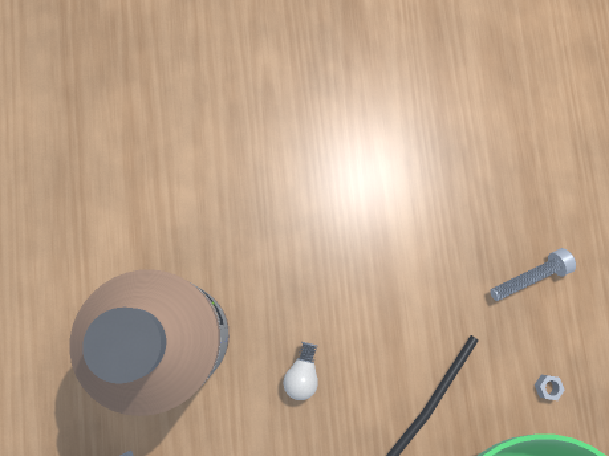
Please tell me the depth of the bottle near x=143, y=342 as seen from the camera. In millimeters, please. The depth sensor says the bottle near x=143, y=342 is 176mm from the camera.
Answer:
176 mm.
